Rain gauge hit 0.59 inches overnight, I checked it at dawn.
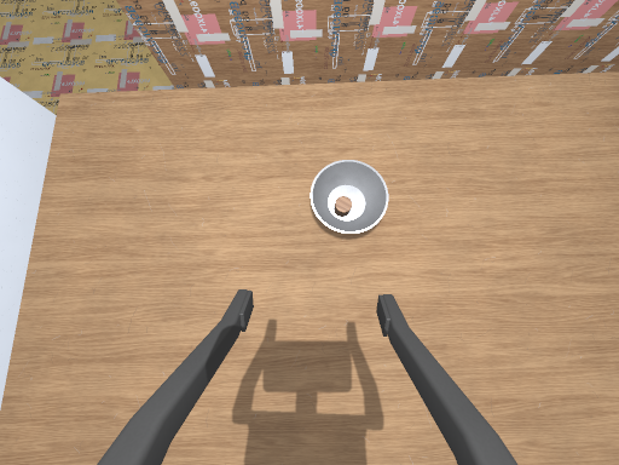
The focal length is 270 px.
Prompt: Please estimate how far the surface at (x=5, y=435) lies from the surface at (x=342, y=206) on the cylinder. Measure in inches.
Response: 19.5 inches

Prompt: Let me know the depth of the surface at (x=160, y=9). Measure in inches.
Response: 23.8 inches

